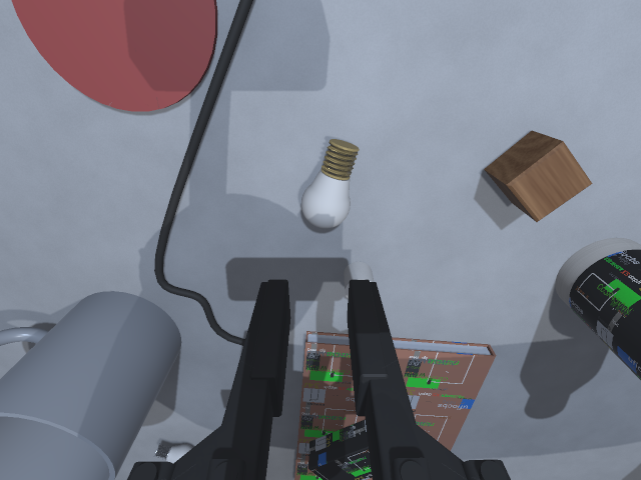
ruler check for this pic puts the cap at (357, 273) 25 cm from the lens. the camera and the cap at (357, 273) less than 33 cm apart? Yes
